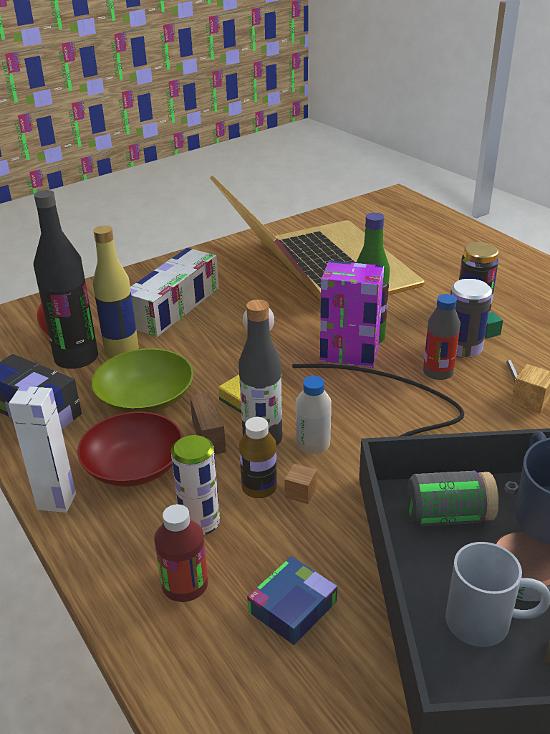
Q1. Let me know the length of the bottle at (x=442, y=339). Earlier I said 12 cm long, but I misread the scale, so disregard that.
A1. approximately 14.6 cm

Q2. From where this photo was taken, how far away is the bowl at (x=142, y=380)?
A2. approximately 132 cm

